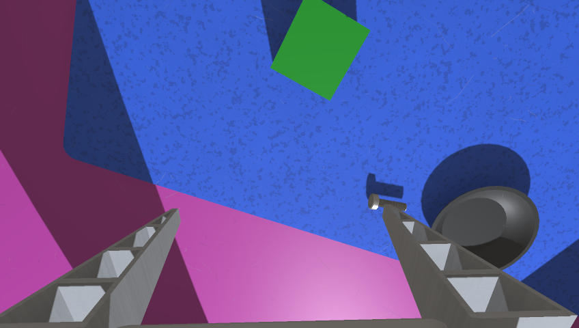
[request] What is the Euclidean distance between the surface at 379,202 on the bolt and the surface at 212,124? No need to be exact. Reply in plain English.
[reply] About 5 inches.
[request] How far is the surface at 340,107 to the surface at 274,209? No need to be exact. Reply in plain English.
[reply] It comes to 3 inches.
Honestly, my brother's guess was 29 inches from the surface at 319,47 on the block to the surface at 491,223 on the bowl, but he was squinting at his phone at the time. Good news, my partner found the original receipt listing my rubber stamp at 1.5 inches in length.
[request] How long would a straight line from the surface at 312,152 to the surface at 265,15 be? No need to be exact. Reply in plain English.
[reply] About 4 inches apart.
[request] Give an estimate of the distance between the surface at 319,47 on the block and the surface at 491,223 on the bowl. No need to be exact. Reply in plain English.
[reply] Close to 7 inches.
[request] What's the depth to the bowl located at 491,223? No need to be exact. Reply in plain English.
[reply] Maybe 9 inches.
